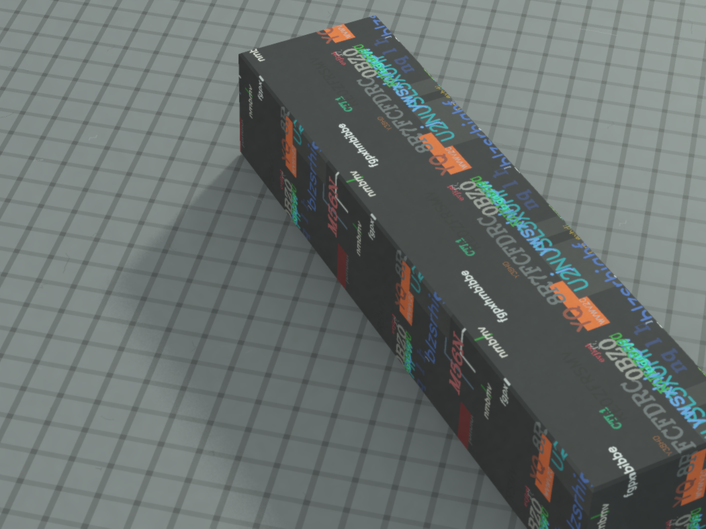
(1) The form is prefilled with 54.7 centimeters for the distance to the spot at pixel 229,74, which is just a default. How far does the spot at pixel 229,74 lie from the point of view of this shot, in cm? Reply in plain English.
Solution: I'd estimate 65 centimeters.
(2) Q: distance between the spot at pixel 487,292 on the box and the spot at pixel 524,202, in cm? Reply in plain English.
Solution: roughly 4 centimeters
